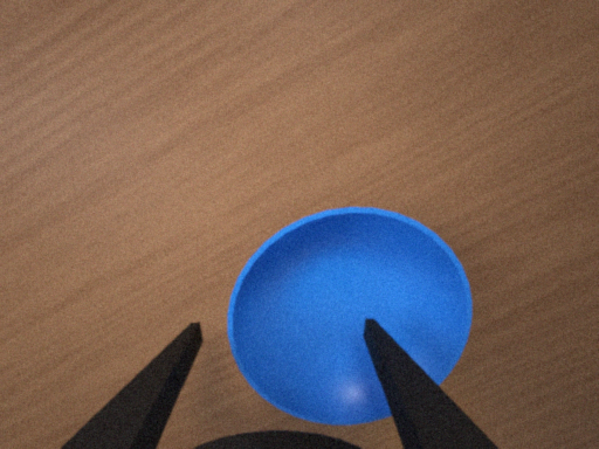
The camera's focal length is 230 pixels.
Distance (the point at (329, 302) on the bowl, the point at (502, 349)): 145 millimeters
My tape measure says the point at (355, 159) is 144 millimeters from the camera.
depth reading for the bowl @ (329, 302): 160 millimeters
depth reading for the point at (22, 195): 144 millimeters
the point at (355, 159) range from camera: 144 millimeters
